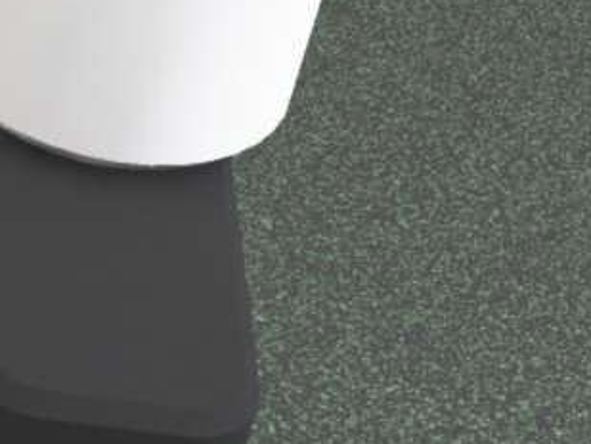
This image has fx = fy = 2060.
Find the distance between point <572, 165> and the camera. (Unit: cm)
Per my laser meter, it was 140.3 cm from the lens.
140.3
